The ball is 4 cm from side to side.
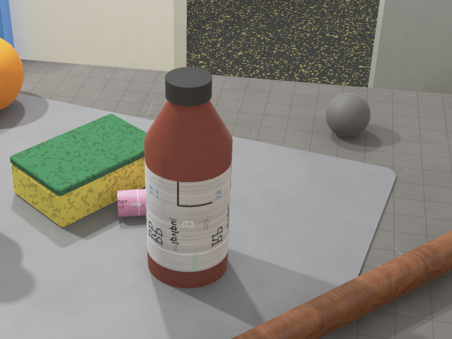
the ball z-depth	75 cm
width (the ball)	4 cm
